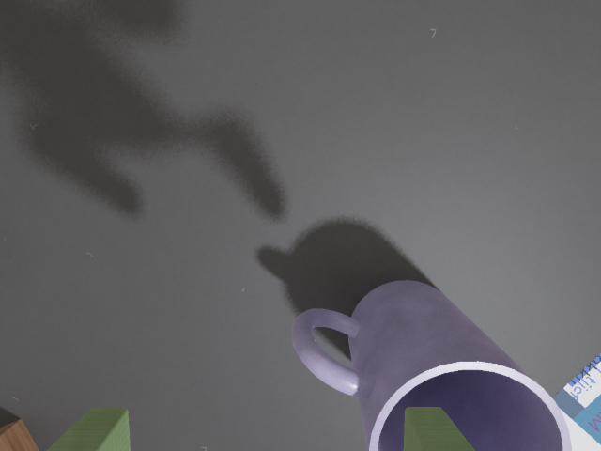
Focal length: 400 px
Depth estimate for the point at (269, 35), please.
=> Around 9.3 inches.
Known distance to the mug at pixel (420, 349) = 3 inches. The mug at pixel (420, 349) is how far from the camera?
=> You said it's 3 inches.
